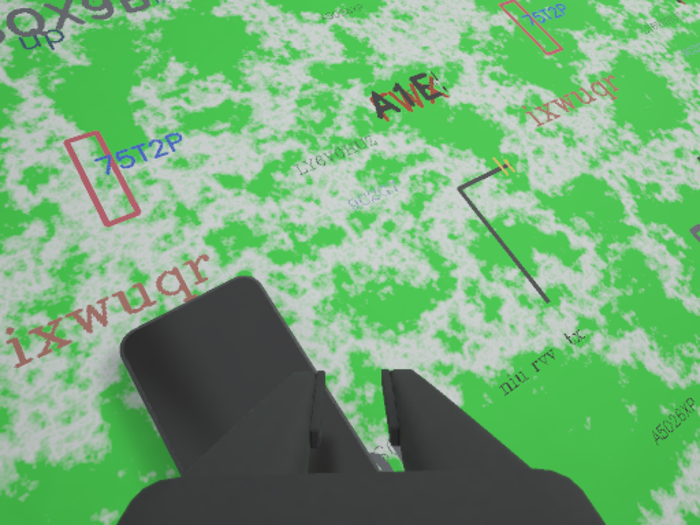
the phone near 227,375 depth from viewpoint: 8.3 inches.
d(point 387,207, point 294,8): 6.6 inches.
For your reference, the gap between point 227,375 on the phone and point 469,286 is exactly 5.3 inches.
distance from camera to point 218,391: 8.2 inches.
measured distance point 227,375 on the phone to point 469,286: 5.3 inches.
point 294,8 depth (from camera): 13.2 inches.
